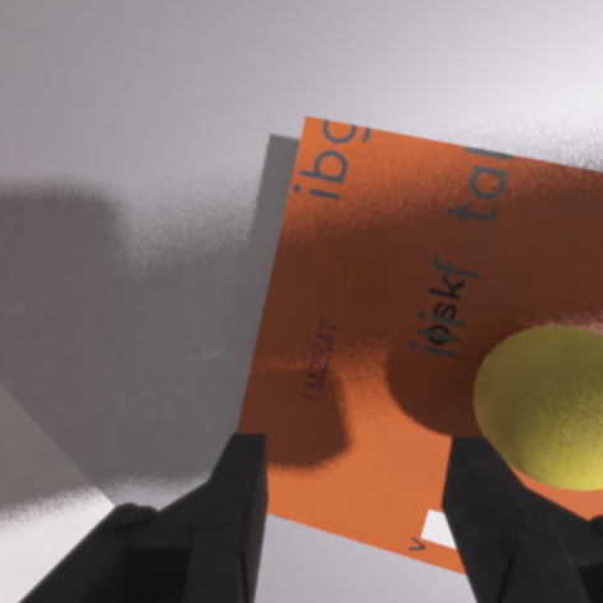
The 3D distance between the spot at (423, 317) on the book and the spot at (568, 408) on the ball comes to 2 in.
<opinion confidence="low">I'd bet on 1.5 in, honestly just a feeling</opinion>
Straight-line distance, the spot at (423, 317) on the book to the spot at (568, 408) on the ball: 2 in.
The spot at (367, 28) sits 5.7 in from the camera.
